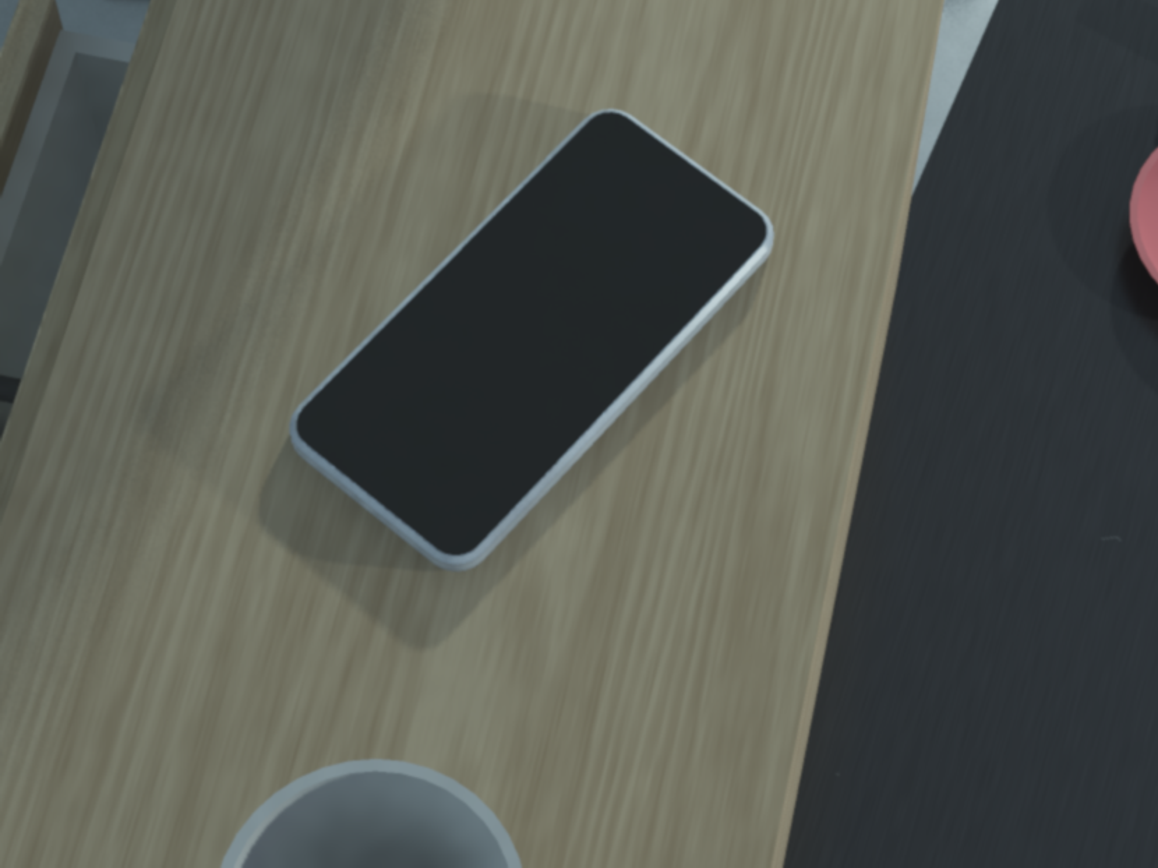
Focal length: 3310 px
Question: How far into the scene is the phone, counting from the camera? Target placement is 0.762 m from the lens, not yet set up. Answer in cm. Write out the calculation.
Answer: Physical span ≈ 7.0 cm
Endpoints: (447, 255), (617, 415)
Apparent span = √((617 - 447)² + (415 - 255)²) = 233 px
Distance from the camera = focal length × physical span / apparent span = 3310 × 7.0 / 233 = 99.4 cm
